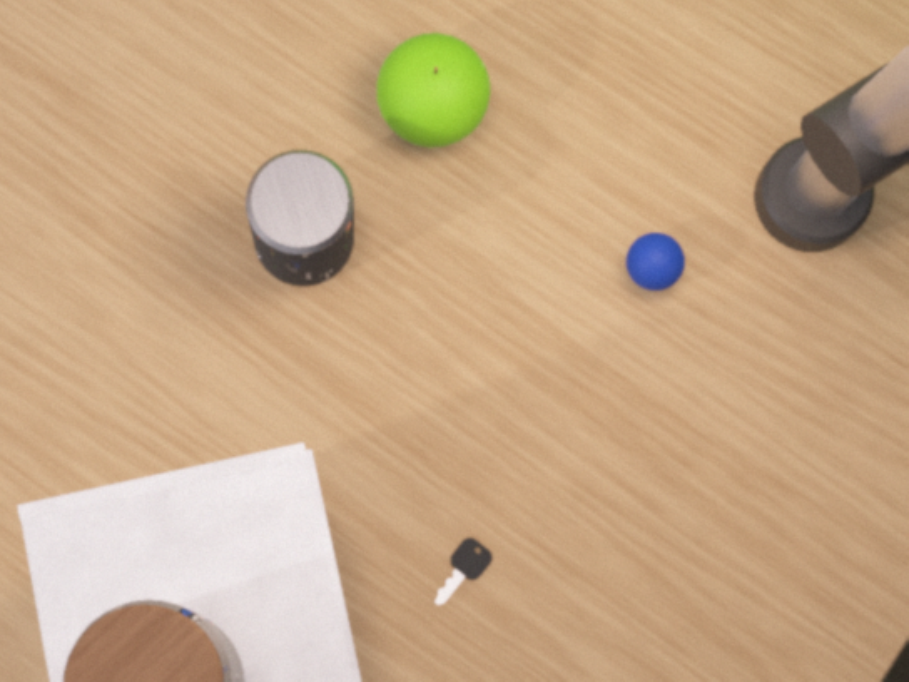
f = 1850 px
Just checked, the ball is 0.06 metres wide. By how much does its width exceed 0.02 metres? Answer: 0.04 metres
